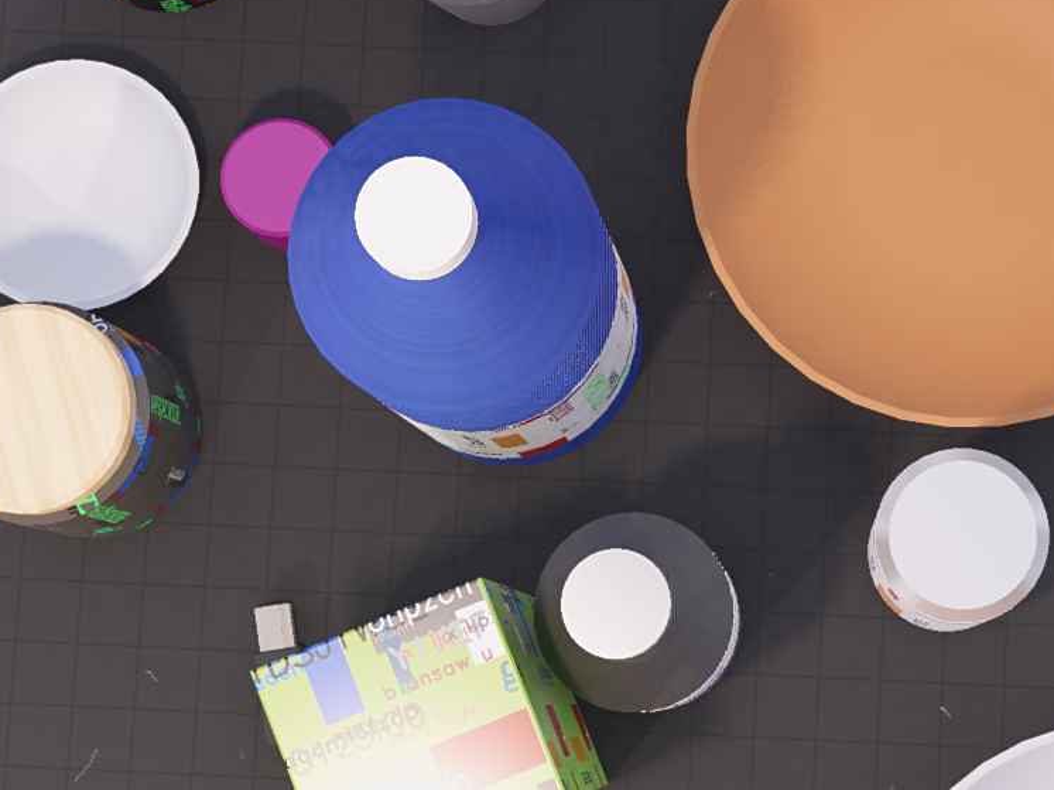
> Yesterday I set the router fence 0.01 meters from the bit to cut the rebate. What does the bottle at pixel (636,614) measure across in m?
0.062 meters.
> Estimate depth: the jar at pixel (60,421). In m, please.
1.081 meters.
